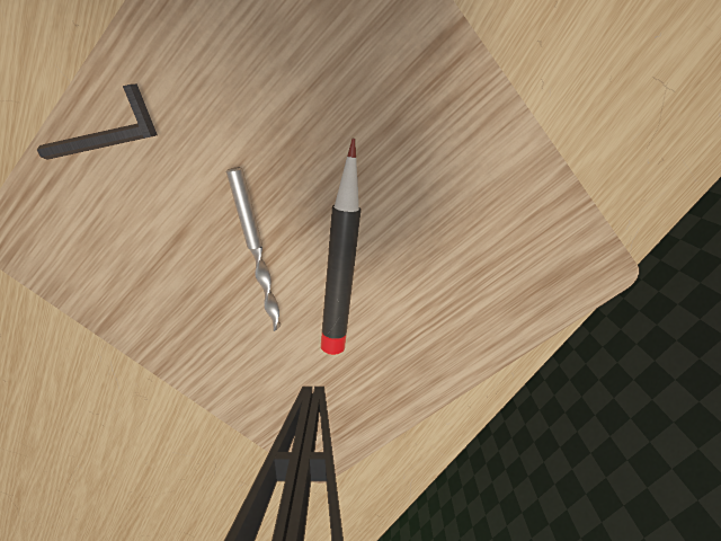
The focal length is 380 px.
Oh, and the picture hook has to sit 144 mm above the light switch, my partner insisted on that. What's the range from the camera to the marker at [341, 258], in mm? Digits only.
224
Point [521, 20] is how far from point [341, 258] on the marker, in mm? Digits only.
151
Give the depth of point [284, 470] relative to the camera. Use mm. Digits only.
101
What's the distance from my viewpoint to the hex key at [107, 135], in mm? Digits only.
205
